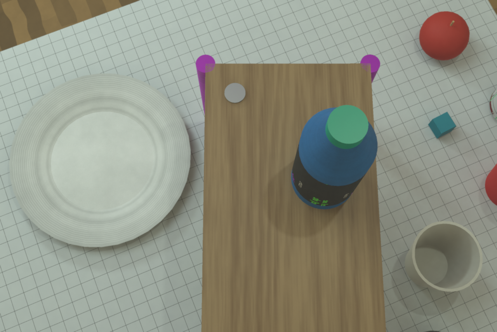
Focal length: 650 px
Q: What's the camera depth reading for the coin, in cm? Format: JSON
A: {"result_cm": 64.6}
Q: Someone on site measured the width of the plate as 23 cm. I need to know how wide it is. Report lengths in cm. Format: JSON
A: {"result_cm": 23}
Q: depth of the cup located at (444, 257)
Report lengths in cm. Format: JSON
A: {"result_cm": 81}
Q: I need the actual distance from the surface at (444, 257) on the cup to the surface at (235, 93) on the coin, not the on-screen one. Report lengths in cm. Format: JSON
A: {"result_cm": 35.3}
